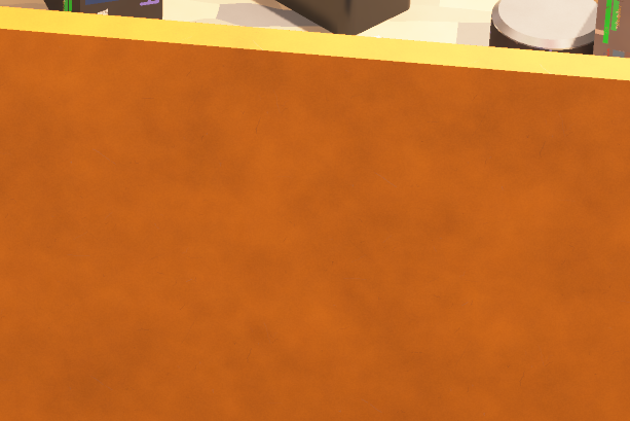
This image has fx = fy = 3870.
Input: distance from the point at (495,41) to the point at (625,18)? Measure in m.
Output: I get 0.1m.
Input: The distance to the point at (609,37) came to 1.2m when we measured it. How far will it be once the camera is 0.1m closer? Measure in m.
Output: Going by the figure you gave, it's 1.1m.
